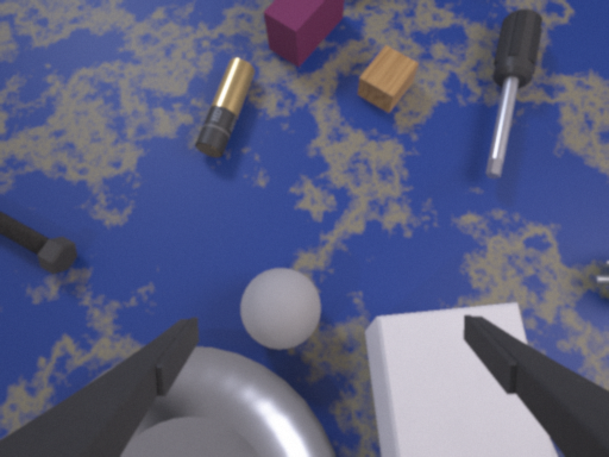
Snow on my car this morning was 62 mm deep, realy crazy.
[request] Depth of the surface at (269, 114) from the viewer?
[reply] About 318 mm
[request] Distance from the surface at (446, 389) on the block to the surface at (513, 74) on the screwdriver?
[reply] About 205 mm
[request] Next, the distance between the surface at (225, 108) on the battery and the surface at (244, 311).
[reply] About 132 mm
